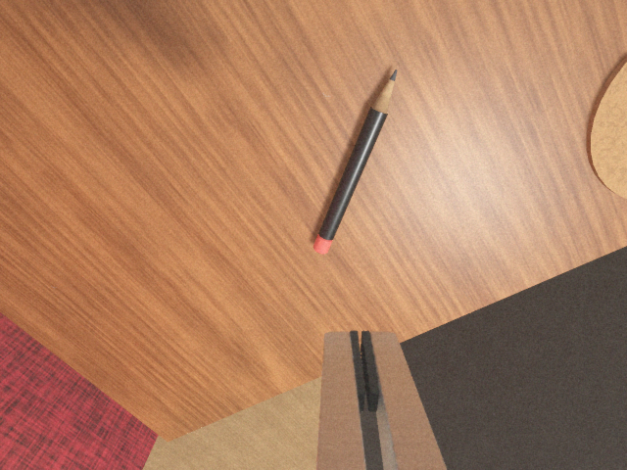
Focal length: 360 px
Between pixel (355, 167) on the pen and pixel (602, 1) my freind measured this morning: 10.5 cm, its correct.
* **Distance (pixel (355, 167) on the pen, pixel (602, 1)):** 10.5 cm
